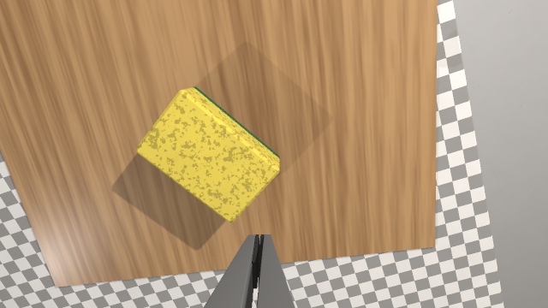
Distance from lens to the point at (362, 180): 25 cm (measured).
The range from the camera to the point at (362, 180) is 25 cm.
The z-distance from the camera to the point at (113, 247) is 27.3 cm.
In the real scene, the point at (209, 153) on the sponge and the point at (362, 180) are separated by 12.7 cm, point to point.
